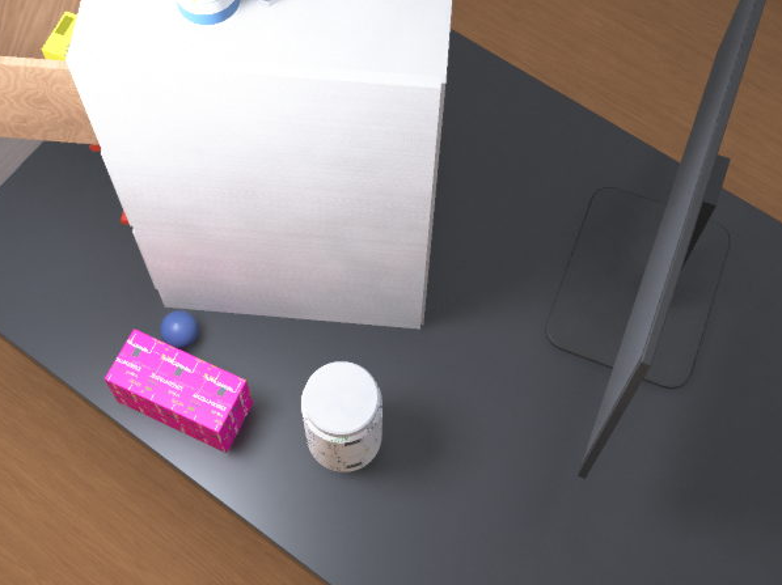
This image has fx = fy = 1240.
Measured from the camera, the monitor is 1.47 m away.
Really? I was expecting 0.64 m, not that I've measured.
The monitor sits 1.47 m from the camera.
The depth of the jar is 1.24 m.
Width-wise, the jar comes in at 0.08 m.
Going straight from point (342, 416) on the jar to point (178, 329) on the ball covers 0.25 m.
